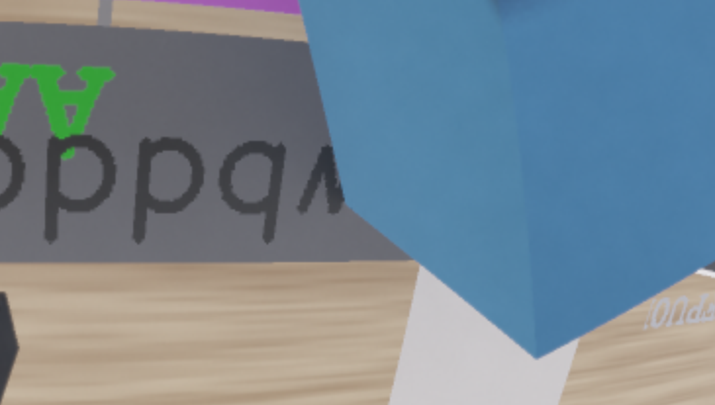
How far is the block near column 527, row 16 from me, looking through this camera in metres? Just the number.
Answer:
0.091
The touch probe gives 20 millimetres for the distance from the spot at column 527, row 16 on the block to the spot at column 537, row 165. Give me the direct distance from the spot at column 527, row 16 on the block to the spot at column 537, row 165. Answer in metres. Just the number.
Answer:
0.02
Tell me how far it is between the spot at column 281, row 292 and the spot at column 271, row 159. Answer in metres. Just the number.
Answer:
0.032
